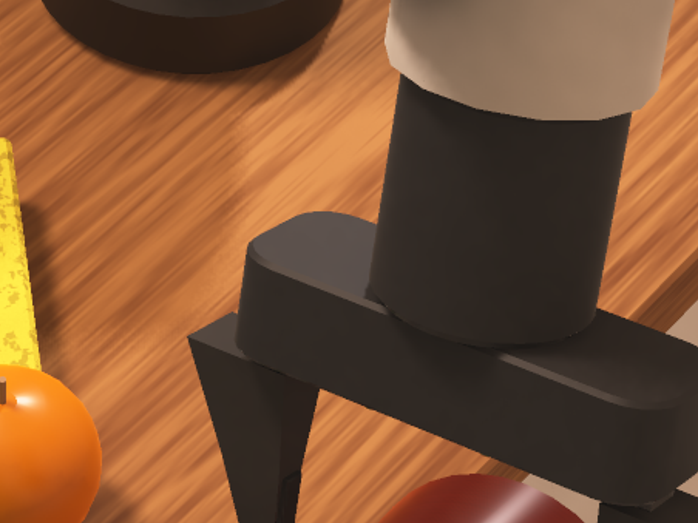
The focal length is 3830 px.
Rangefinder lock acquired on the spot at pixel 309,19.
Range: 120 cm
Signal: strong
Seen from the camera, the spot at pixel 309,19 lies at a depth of 120 cm.
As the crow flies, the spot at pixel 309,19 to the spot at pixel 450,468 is 17.7 cm.
